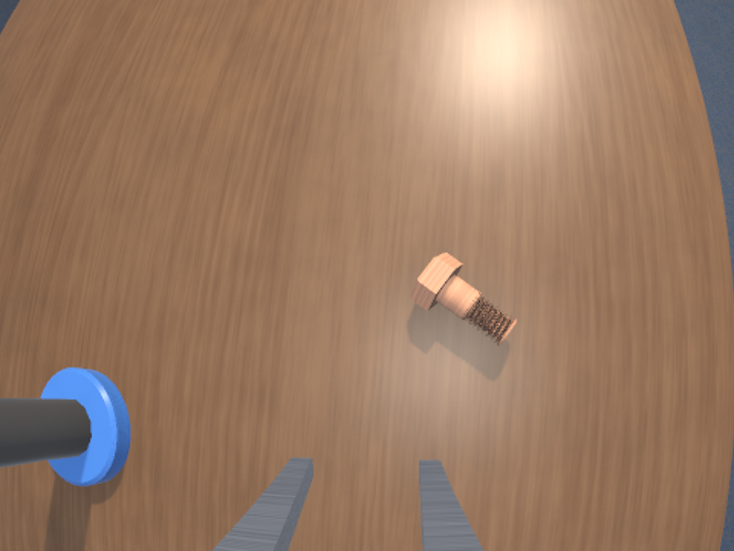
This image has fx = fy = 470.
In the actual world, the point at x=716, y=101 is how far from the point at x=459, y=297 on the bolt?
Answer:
59 inches
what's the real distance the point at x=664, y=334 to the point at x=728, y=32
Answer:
69 inches
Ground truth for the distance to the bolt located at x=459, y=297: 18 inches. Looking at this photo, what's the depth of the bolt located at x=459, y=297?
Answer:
18 inches
